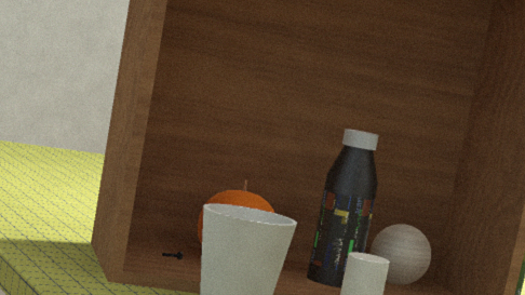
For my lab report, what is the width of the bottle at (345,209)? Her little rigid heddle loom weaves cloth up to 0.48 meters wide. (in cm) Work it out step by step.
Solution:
Depth ≈ 103.1 cm
Endpoints: (320, 203), (371, 213)
Span in pixels = √((371 − 320)² + (213 − 203)²) = 52 px
Focal length ≈ 1180 px
Real span = depth × span in pixels ÷ focal length = 103.1 × 52 ÷ 1180 = 4.5 cm
